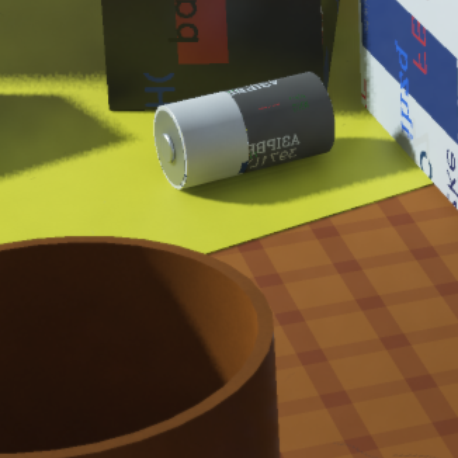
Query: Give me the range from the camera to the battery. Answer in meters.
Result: 0.733 metres.
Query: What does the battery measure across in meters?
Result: 0.026 metres.
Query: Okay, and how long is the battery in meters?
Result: 0.055 metres.
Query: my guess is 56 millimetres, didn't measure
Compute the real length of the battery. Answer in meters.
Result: 0.055 metres.
